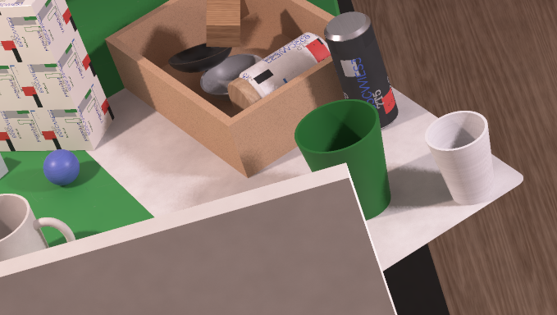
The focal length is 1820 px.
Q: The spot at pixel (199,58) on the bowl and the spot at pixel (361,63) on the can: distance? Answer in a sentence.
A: As the crow flies, the spot at pixel (199,58) on the bowl to the spot at pixel (361,63) on the can is 0.3 meters.
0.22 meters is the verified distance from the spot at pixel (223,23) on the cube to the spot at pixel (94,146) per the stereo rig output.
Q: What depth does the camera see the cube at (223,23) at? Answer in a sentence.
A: The distance between the lens and the cube at (223,23) is 2.19 meters.
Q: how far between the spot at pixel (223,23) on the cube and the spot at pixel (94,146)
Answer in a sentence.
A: The straight-line distance between the spot at pixel (223,23) on the cube and the spot at pixel (94,146) is 0.22 meters.
